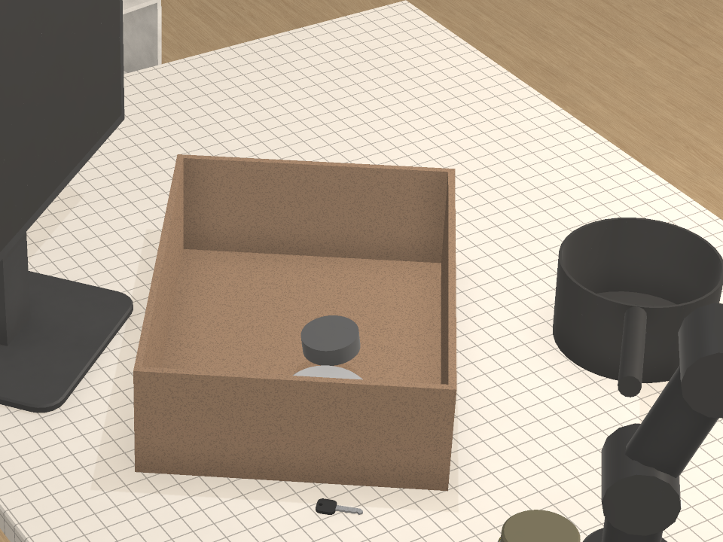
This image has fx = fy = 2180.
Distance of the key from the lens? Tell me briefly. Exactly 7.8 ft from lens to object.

The depth is 7.8 ft.

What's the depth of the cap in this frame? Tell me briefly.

8.3 ft from the camera.

